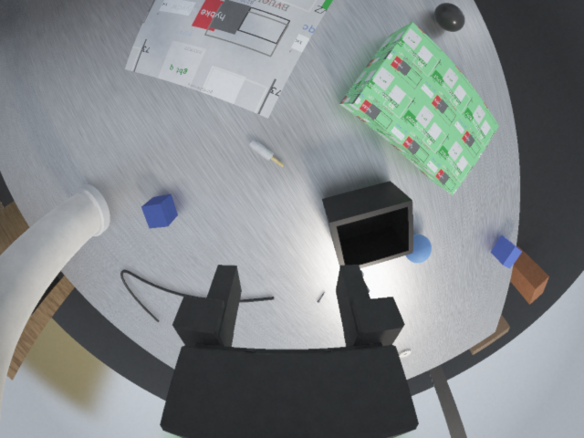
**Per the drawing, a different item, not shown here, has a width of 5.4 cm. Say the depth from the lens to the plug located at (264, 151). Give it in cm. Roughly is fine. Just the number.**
25

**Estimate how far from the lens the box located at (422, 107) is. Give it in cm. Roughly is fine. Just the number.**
18

